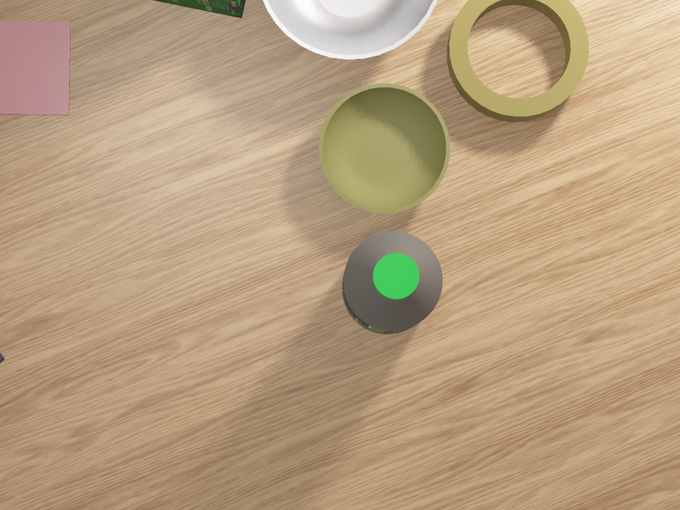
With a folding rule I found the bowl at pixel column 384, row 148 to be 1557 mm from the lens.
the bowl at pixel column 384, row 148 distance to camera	1557 mm
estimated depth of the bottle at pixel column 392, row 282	1361 mm
